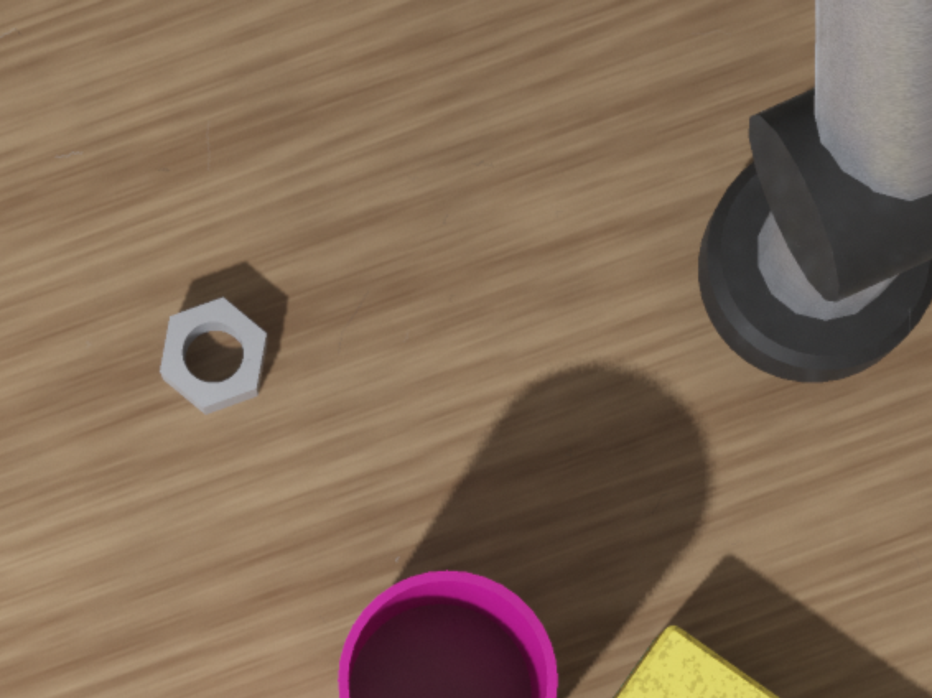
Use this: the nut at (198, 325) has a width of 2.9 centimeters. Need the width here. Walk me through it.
Real span ~ 2.9 cm, as given
Answer: 2.9 cm
